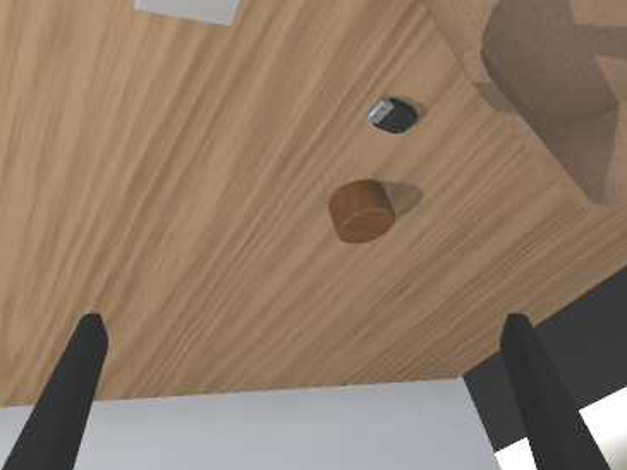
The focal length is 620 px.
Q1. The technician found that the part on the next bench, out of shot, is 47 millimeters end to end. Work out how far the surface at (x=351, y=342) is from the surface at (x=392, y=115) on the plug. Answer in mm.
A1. About 336 millimeters

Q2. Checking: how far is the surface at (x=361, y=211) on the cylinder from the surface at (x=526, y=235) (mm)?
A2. About 210 millimeters

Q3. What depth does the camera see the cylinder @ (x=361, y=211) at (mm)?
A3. About 381 millimeters

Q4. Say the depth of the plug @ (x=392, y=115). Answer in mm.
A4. About 336 millimeters

